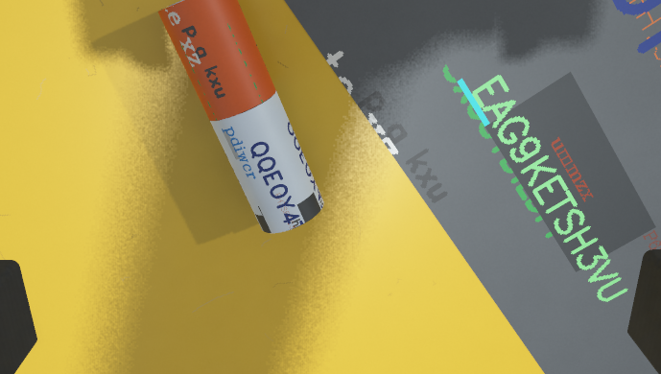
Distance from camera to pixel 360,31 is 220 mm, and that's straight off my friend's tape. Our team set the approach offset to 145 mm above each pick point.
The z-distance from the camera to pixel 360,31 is 220 mm.
